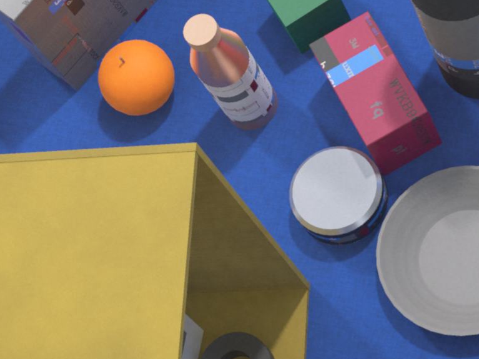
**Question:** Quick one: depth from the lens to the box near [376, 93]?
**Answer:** The camera sees the box near [376, 93] at a depth of 1.41 m.

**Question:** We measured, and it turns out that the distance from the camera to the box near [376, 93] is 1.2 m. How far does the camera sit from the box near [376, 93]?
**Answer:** The distance from the camera to the box near [376, 93] is 1.2 m.

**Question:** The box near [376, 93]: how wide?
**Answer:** The box near [376, 93] has a width of 0.05 m.

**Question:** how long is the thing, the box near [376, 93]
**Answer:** The overall length of the box near [376, 93] works out to 0.12 m.

